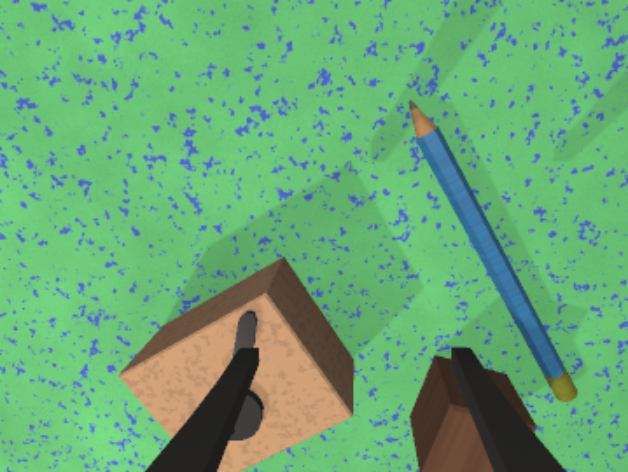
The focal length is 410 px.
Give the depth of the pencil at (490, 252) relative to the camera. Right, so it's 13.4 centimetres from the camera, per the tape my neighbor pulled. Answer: 13.4 centimetres
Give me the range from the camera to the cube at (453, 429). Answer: approximately 13 centimetres
